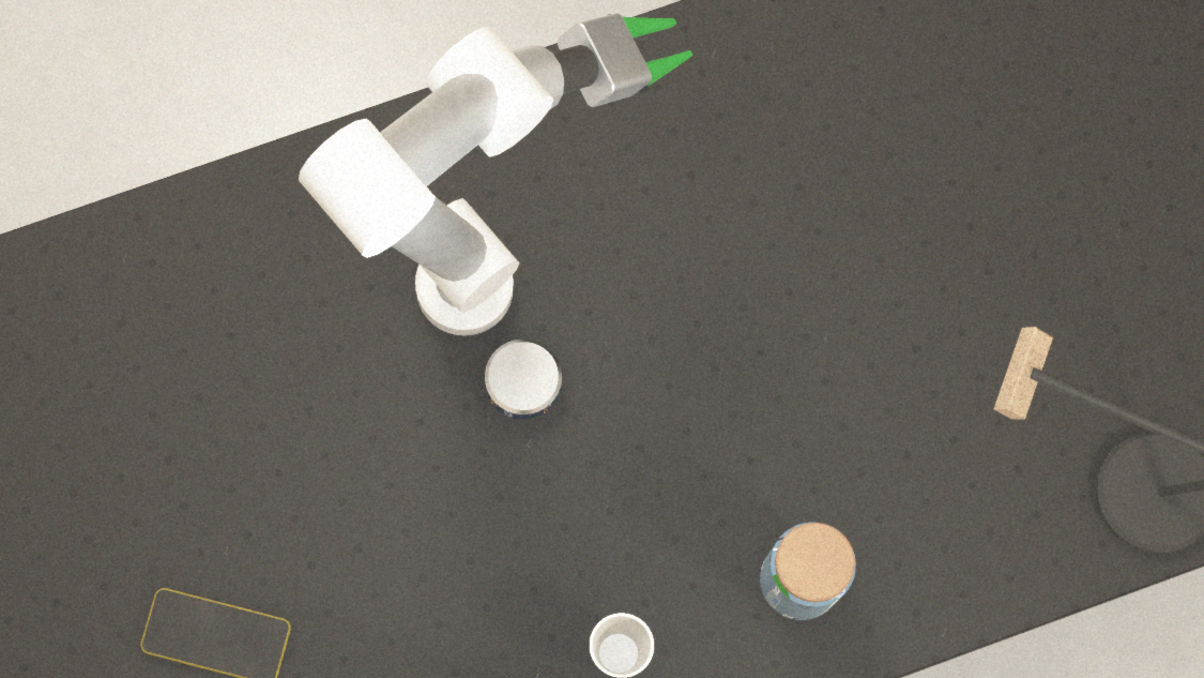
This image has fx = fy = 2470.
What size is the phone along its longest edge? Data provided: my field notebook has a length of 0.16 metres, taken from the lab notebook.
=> ~0.15 metres
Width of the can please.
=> ~0.08 metres
